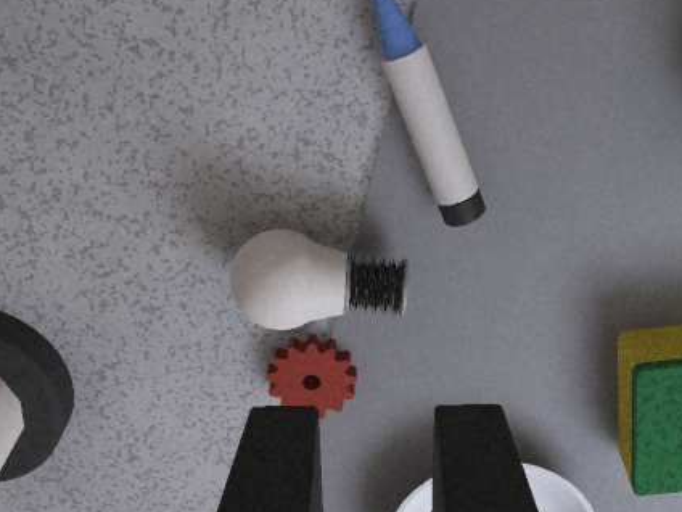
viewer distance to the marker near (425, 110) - 356 mm.
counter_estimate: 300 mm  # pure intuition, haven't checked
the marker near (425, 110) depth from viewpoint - 356 mm.
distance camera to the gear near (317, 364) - 421 mm.
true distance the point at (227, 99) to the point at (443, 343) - 149 mm.
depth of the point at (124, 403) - 448 mm.
